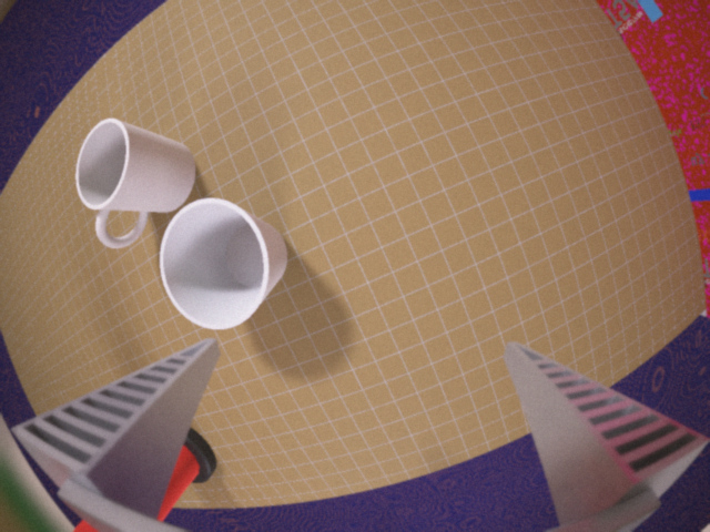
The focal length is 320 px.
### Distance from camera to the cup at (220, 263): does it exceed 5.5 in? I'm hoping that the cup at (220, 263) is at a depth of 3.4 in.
yes

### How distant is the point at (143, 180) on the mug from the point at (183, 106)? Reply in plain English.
Straight-line distance, the point at (143, 180) on the mug to the point at (183, 106): 4.6 in.

